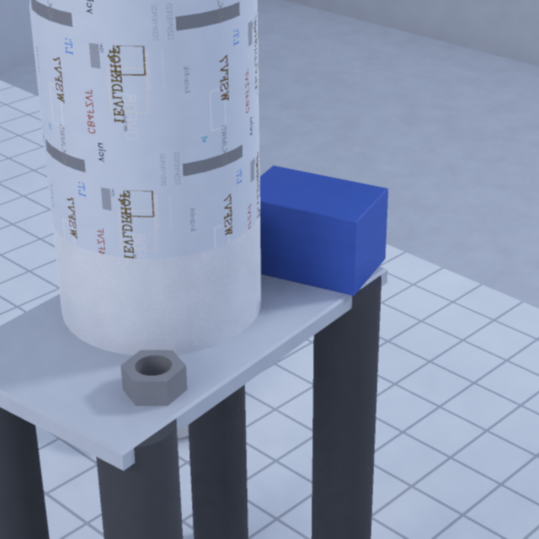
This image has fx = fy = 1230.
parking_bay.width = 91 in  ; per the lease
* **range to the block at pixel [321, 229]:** 19 in
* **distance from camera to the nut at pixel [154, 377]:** 16 in
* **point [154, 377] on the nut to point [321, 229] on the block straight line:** 4 in
